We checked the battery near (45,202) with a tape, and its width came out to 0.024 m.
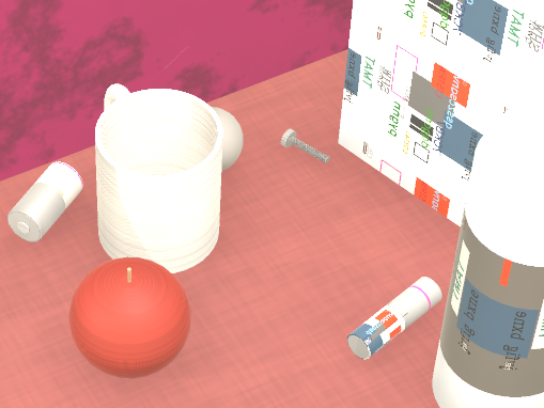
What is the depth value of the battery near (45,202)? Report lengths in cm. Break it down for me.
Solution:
True span ≈ 2.4 cm, as given
Edges: (30, 189), (60, 214)
Apparent span = √((60 − 30)² + (214 − 189)²) = 39 px
Focal length ≈ 1890 px
Distance from the camera = focal length × true span ÷ apparent span = 1890 × 2.4 ÷ 39 = 116.3 cm
